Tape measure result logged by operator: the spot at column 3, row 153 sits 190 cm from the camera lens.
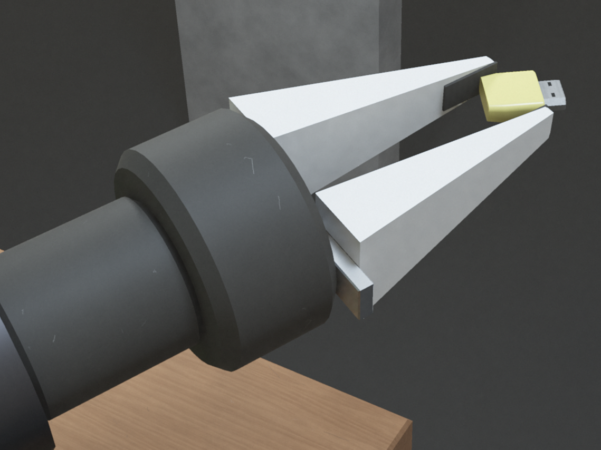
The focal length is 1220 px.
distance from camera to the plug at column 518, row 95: 44.7 cm
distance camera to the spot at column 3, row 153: 190 cm
